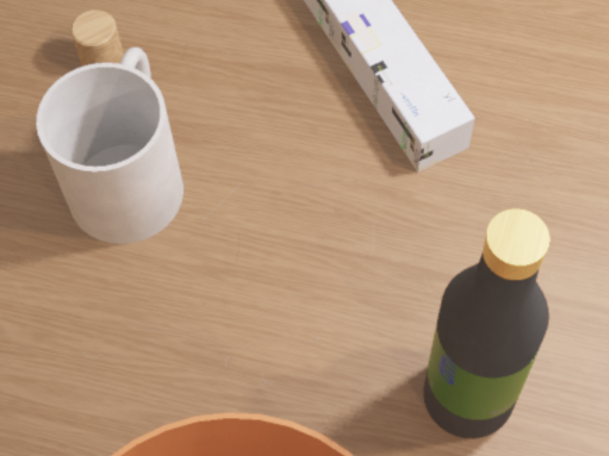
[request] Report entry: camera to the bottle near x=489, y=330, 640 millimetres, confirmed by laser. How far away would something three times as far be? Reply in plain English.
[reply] That comes to 1920 millimetres.
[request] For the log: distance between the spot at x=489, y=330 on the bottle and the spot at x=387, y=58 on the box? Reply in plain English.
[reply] The distance from the spot at x=489, y=330 on the bottle to the spot at x=387, y=58 on the box is 298 millimetres.
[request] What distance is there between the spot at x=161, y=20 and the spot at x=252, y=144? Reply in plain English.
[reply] Between the spot at x=161, y=20 and the spot at x=252, y=144, the distance is 139 millimetres.
